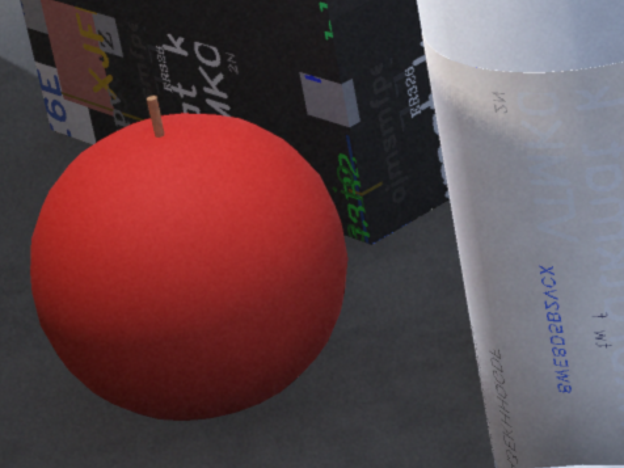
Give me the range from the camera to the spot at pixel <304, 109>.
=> about 0.697 meters
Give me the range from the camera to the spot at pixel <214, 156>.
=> about 0.602 meters
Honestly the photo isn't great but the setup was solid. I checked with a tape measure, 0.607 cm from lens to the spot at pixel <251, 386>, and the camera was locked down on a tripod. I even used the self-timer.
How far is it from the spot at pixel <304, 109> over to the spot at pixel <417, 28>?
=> about 0.039 meters
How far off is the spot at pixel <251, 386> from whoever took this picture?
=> 0.607 cm can't be right. It looks like about 0.607 meters.
